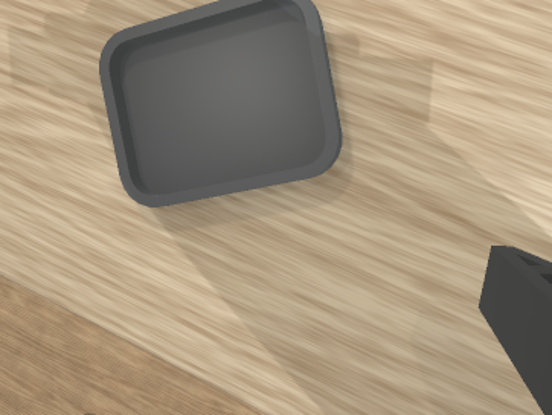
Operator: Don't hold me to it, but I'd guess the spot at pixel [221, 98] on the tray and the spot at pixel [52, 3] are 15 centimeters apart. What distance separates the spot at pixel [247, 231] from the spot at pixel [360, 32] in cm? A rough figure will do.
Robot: 13
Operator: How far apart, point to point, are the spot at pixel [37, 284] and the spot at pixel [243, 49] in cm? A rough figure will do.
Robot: 21
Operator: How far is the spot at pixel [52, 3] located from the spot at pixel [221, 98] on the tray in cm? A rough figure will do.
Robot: 13
